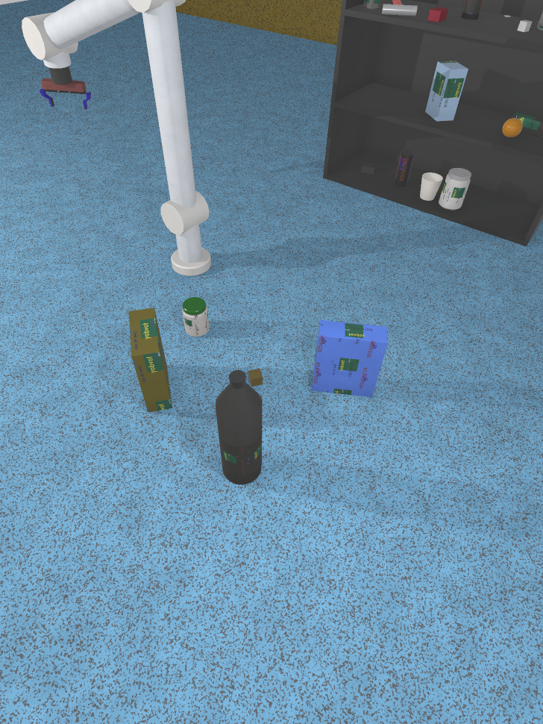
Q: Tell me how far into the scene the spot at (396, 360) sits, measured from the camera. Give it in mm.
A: ~1264 millimeters
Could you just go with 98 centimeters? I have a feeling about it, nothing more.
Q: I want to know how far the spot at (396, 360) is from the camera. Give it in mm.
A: ~1264 millimeters
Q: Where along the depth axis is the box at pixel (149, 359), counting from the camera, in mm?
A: ~998 millimeters
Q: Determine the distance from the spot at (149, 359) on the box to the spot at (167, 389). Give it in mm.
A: ~111 millimeters
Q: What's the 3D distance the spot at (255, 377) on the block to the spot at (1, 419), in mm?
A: ~621 millimeters
